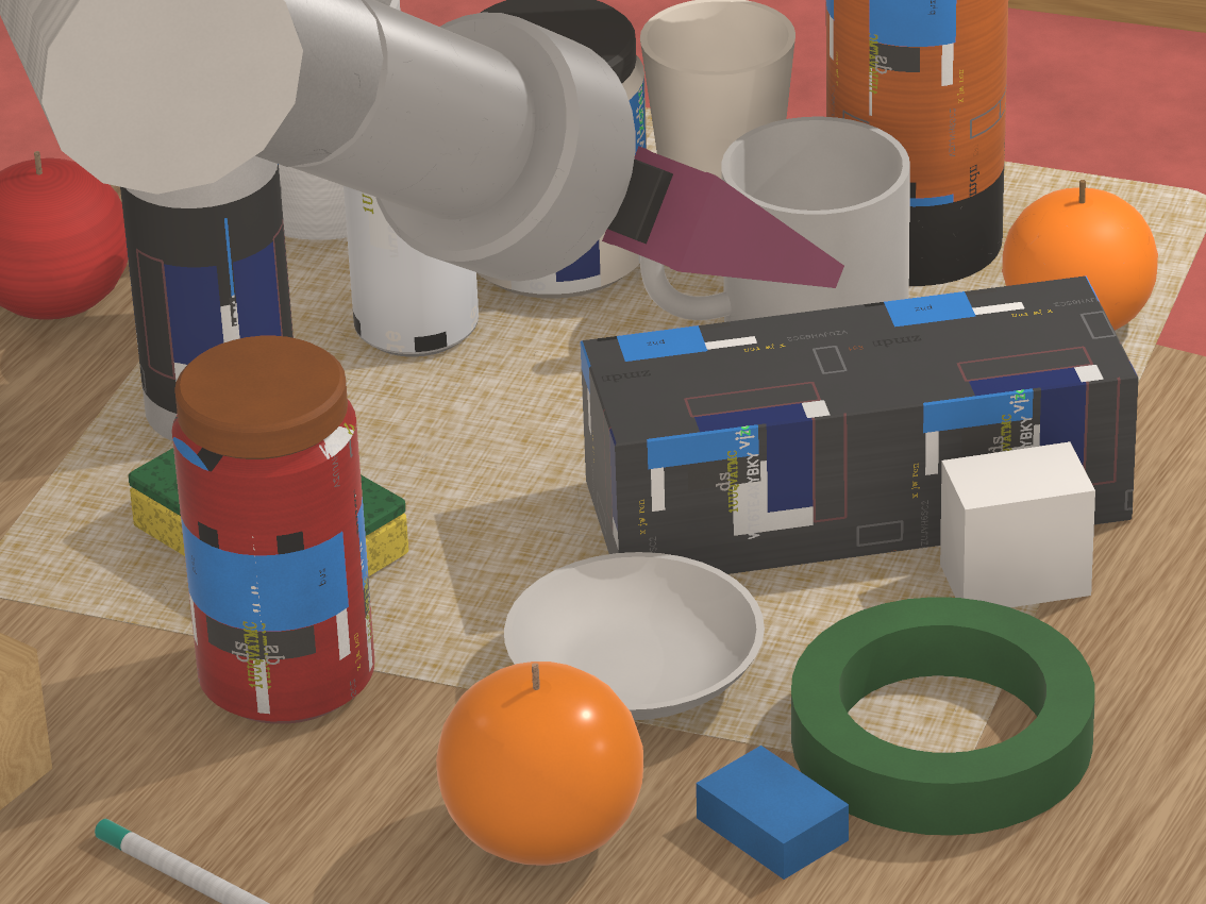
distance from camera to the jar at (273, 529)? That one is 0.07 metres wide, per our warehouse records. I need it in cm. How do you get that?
Physical size = 7.0 cm (given)
Endpoints: (183, 539), (363, 520)
Size in the image = sqrt((363 - 183)^2 + (539 - 520)^2) = 181 px
Focal length ≈ 4420 px
Distance from the camera = focal length * physical size / size in the image = 4420 * 7.0 / 181 = 170.9 cm
